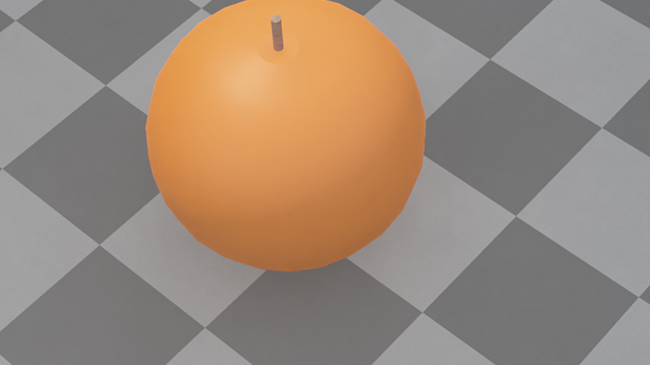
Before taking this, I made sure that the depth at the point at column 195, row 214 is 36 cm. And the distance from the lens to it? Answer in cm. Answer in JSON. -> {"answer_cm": 36}
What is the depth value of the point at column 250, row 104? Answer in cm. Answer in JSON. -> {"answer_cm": 34.6}
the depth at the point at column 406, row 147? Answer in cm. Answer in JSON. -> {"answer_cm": 36}
